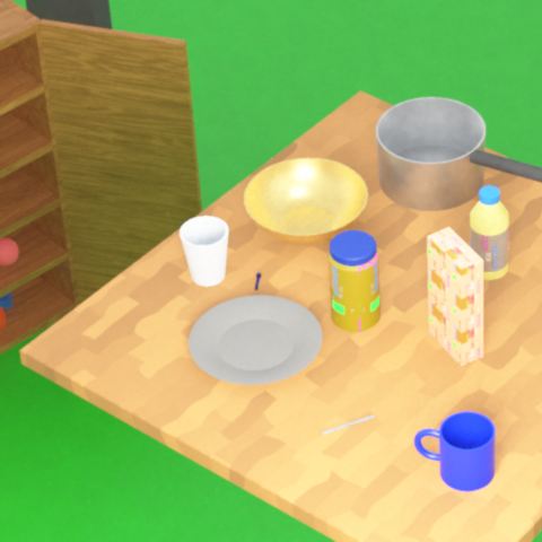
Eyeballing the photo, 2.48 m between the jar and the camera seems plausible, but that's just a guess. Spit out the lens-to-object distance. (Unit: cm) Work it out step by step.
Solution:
Physical size ≈ 15.0 cm
Edges: (352, 230), (356, 331)
Size in the image = √((356 - 352)² + (331 - 230)²) = 101 px
Focal length ≈ 2400 px
Depth = focal length × physical size / size in the image = 2400 × 15.0 / 101 = 356.4 cm
